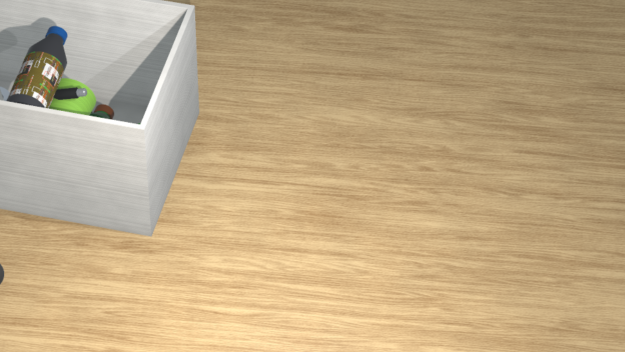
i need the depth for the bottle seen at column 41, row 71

3.15 m

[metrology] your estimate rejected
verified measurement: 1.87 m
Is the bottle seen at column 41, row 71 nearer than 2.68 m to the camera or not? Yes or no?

Yes

